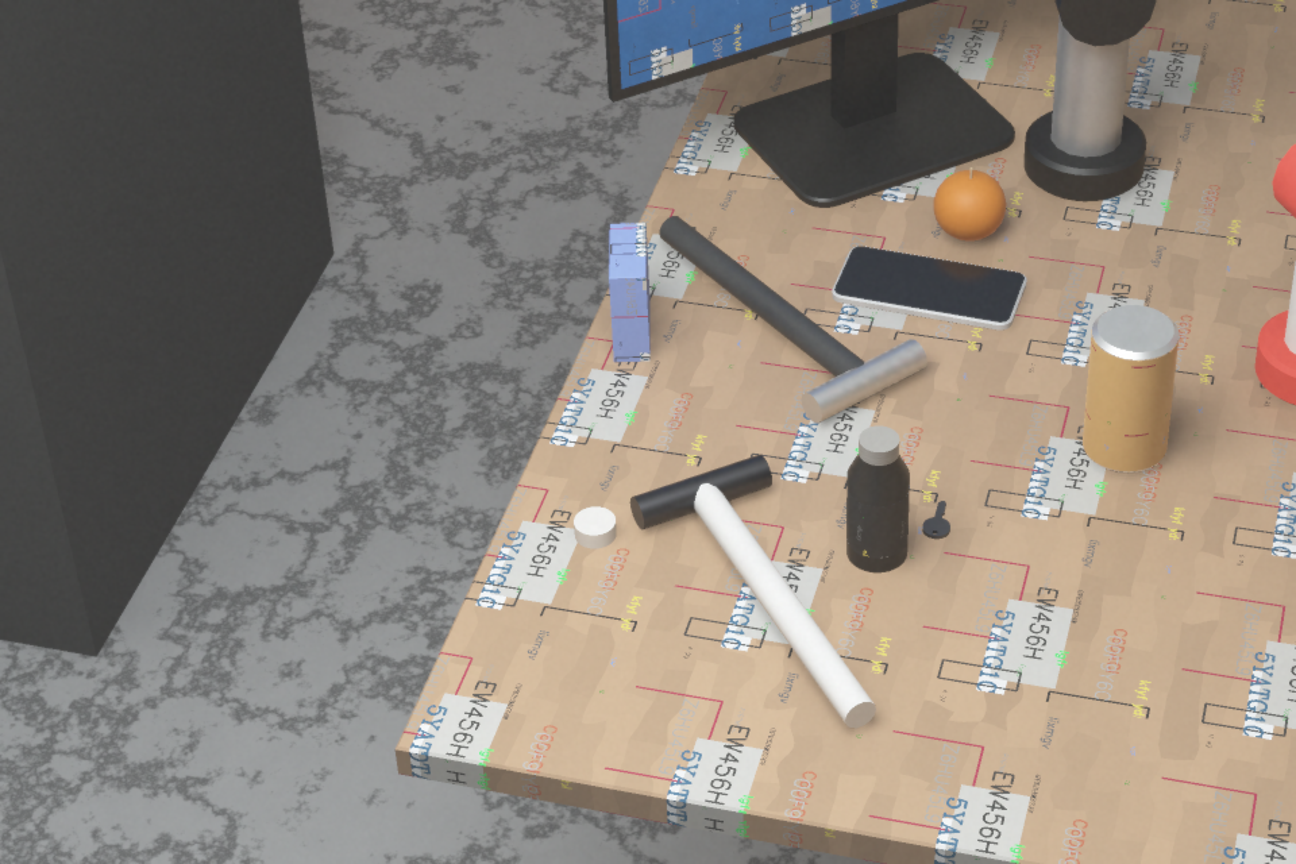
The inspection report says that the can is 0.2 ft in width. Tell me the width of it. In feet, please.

0.2 ft

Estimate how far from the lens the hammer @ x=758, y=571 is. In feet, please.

6.5 ft

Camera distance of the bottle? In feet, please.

6.4 ft

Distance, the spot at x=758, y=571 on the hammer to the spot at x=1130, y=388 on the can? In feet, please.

1 ft

